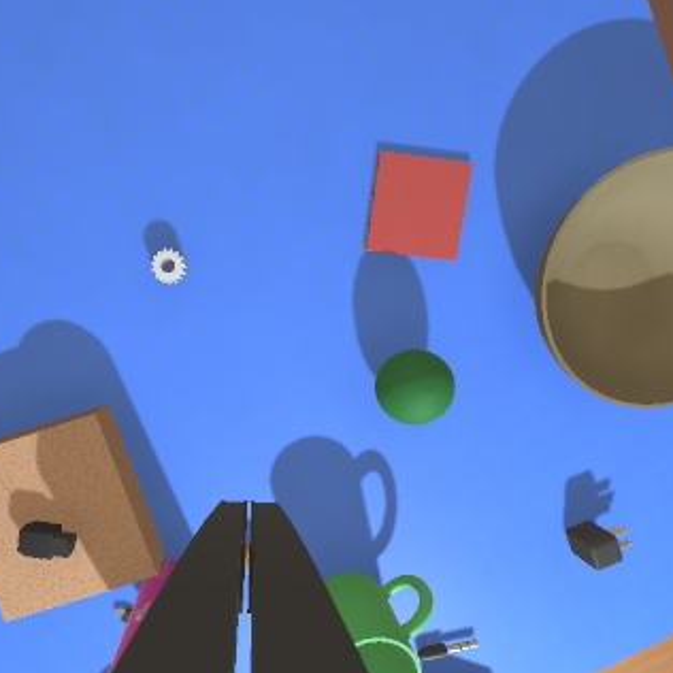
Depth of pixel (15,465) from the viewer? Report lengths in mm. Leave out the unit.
271
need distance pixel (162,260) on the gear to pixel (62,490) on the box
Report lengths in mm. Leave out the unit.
190
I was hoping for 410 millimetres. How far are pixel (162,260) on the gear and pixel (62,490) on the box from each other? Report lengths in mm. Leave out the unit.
190
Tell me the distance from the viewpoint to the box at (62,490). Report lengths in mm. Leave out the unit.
280
